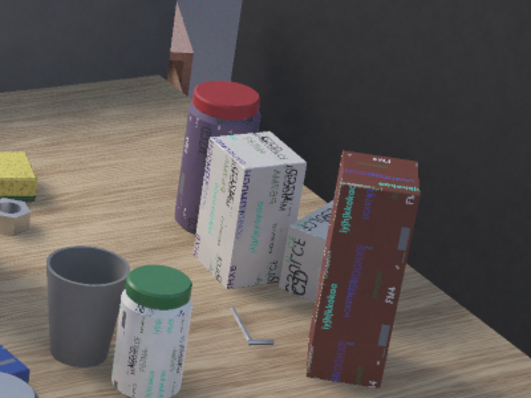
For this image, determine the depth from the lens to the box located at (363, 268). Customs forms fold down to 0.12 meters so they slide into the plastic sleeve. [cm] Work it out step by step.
Physical span ≈ 6.9 cm
Edge pixels: (323, 262), (403, 276)
Span in the image = √((403 − 323)² + (276 − 262)²) = 81 px
Focal length ≈ 1810 px
Distance = focal length × physical span ÷ span in the image = 1810 × 6.9 ÷ 81 = 154.2 cm
